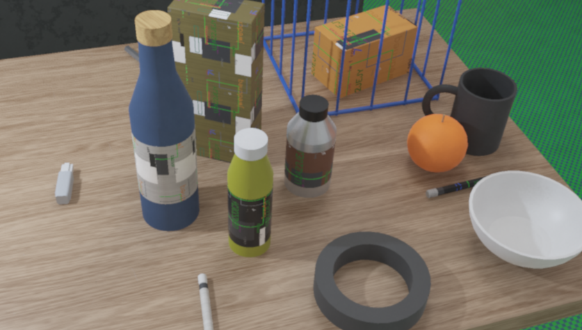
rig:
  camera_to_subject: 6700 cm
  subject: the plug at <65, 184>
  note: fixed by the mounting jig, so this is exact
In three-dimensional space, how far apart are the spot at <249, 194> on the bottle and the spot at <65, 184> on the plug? 22.7 cm
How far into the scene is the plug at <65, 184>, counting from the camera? That 6700 cm doesn't fit this picture. I'd estimate 75.2 cm.
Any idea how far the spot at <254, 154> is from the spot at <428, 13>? Around 226.7 cm.
